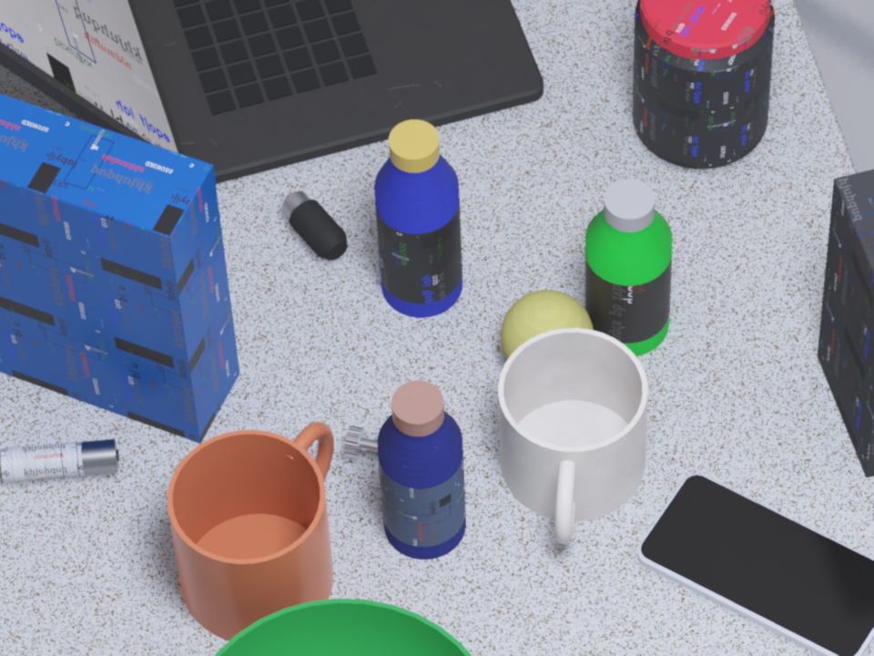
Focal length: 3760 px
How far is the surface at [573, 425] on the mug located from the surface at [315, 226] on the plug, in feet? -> Approx. 0.7 ft
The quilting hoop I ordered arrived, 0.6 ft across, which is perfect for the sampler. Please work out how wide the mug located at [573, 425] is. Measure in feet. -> Approx. 0.3 ft
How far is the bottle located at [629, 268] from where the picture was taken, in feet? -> Approx. 7.3 ft
